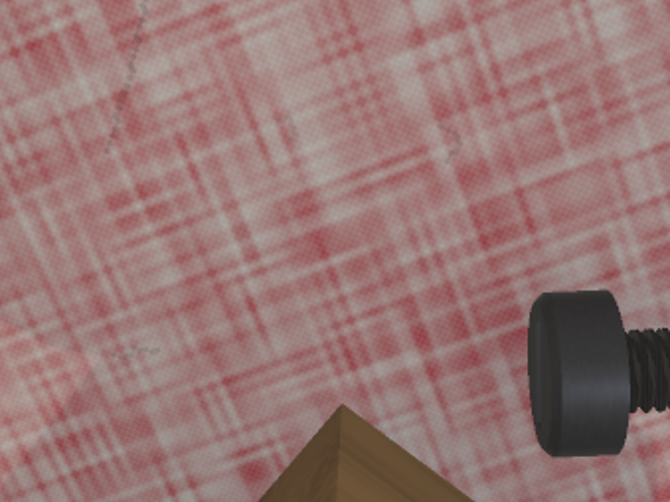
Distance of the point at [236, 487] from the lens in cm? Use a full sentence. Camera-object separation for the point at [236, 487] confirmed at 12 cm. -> The point at [236, 487] is at a depth of 12 centimeters.
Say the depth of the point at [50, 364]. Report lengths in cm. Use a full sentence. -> The point at [50, 364] has a depth from the camera of 11.7 centimeters.
